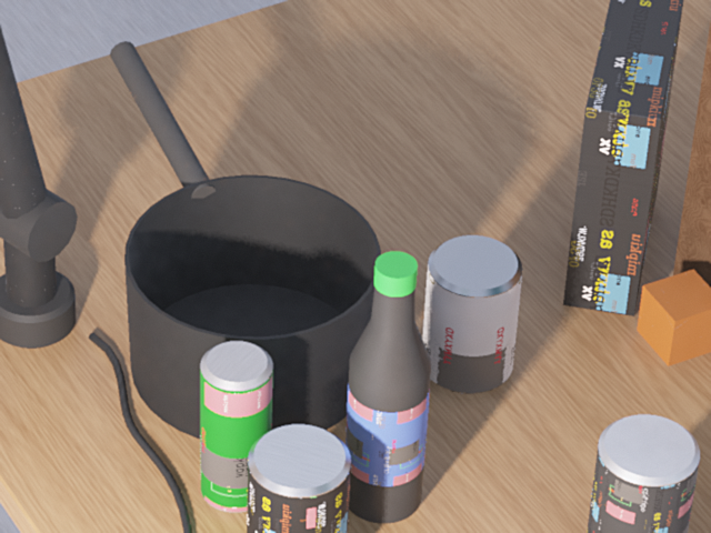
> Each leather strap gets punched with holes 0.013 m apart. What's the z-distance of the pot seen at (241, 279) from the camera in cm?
225
